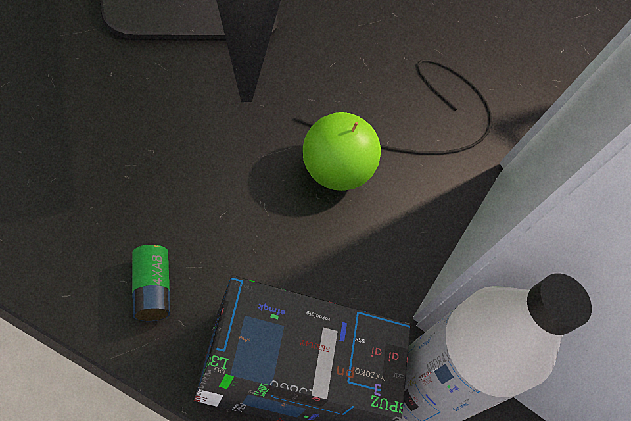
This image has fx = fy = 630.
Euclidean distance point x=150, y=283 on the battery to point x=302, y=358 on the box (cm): 12.7
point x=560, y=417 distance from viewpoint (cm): 49.3
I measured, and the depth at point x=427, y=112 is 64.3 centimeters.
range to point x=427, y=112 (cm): 64.3
